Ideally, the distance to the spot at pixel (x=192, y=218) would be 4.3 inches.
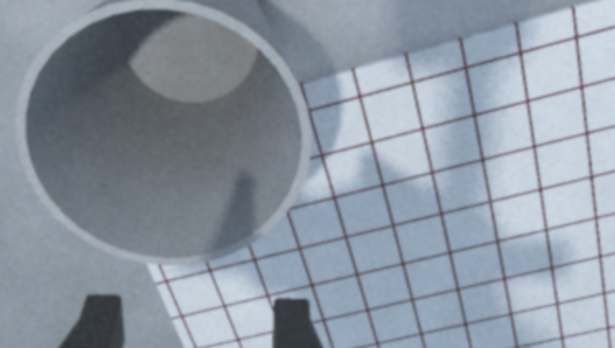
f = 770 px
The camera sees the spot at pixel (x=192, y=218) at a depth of 10.6 inches.
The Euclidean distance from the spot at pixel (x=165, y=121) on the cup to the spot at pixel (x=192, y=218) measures 2.5 inches.
